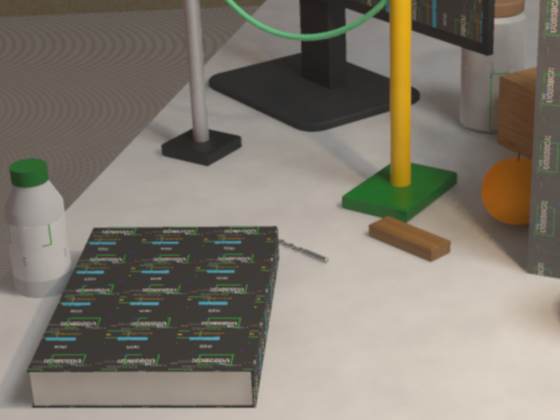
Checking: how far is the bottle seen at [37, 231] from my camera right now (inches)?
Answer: around 40.8 inches
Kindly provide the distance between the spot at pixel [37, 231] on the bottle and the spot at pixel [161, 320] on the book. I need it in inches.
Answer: around 5.9 inches
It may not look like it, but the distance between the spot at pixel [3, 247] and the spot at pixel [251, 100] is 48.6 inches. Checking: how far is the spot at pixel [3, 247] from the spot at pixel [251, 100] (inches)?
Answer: 48.6 inches
